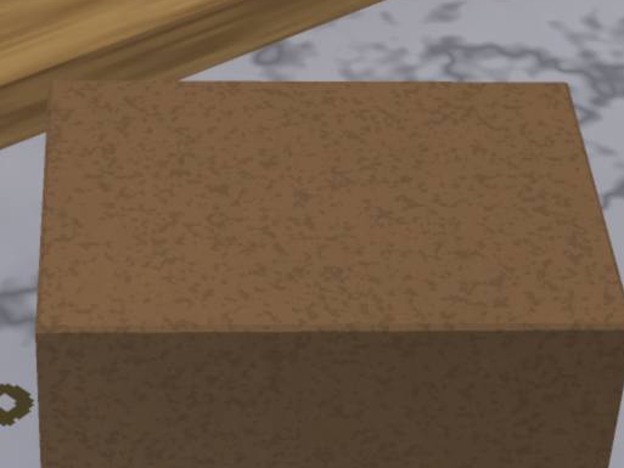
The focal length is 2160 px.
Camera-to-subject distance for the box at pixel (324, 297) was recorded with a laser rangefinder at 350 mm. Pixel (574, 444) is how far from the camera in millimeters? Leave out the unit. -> 364
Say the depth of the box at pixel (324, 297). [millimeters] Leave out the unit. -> 350
